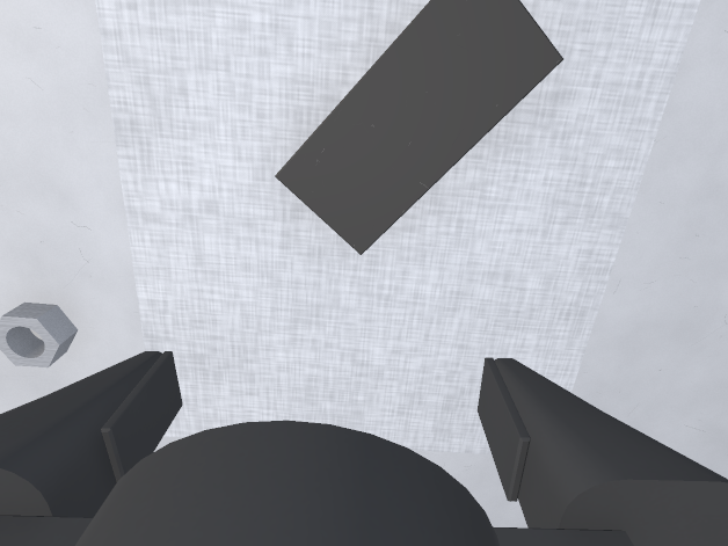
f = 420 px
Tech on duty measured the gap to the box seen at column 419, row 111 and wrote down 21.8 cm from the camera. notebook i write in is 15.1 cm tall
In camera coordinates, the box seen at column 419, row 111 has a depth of 21.8 cm.
